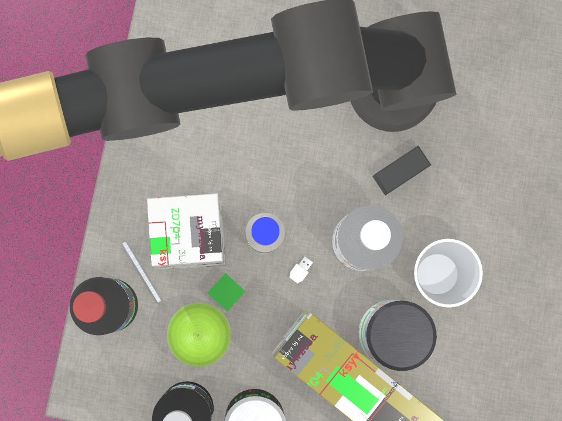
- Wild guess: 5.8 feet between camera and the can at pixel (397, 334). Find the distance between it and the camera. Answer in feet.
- approx. 4.9 feet
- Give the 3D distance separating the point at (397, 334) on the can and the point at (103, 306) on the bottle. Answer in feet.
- approx. 1.1 feet
